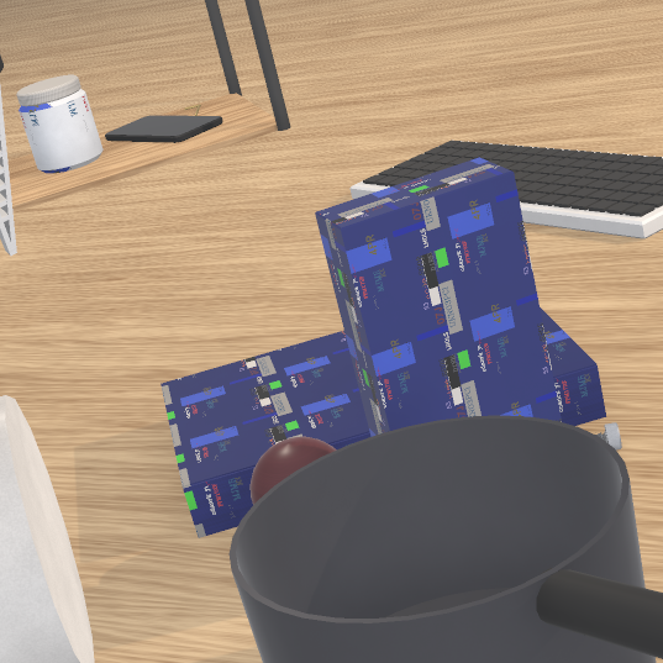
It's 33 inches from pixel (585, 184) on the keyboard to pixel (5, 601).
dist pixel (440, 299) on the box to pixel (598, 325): 11.8 inches
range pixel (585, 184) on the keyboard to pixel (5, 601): 33 inches
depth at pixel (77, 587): 20.6 inches
